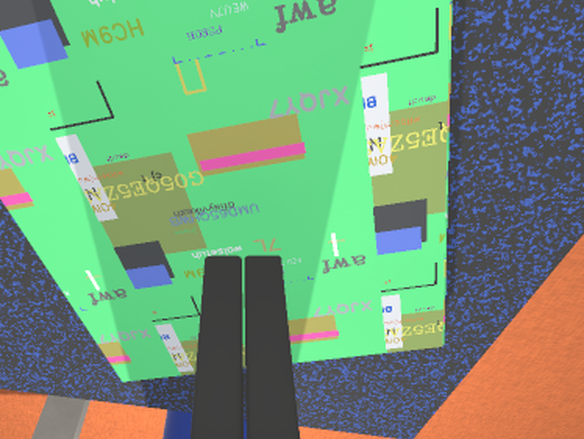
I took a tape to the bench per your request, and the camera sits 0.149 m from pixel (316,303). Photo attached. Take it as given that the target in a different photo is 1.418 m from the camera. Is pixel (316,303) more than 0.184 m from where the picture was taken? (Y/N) N.
